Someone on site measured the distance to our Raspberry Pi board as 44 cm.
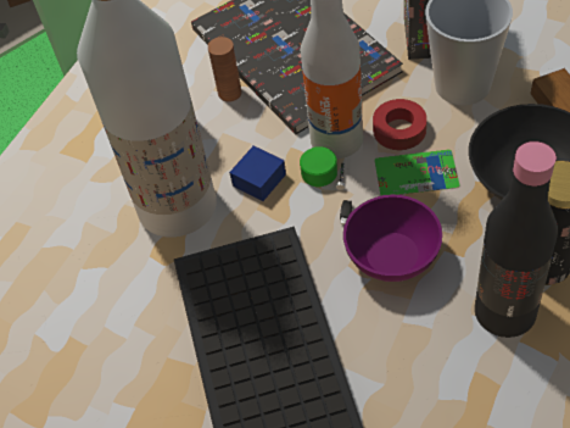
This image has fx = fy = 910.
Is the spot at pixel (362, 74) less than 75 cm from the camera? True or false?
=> false
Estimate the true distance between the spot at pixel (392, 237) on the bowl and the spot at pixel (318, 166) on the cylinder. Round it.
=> 11 cm
